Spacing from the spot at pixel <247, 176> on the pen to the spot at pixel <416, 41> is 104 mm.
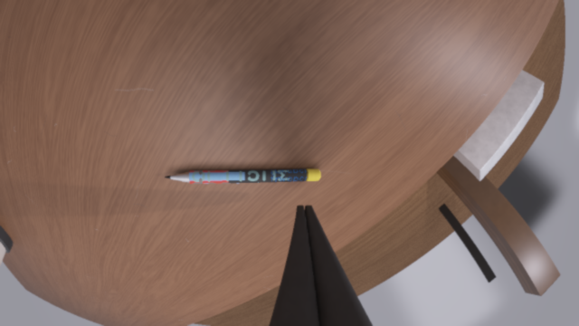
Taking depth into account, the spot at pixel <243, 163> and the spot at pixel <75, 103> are 88 mm apart.
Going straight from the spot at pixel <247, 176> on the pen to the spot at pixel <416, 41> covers 104 mm.
